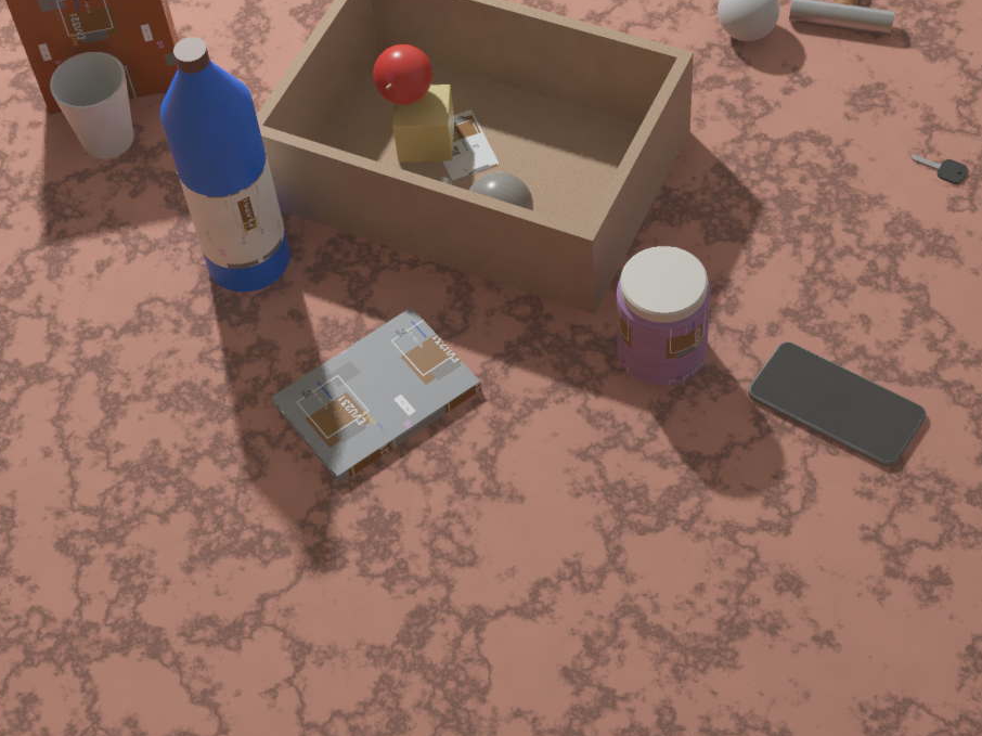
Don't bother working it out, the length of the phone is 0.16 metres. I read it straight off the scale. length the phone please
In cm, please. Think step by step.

Actual size = 16.0 cm (your figure)
No estimate is needed, so the answer is 16.0 cm.
